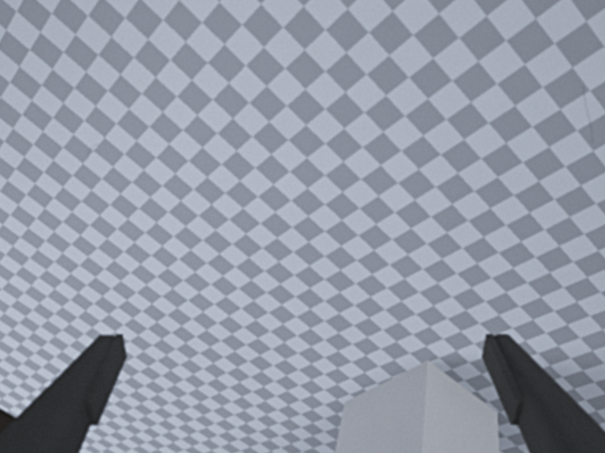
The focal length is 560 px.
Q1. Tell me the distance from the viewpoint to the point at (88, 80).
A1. 10.6 in

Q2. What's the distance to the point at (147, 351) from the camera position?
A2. 15.8 in

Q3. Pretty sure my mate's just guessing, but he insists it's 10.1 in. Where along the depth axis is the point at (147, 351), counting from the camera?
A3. 15.8 in

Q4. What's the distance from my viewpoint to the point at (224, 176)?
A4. 11.3 in

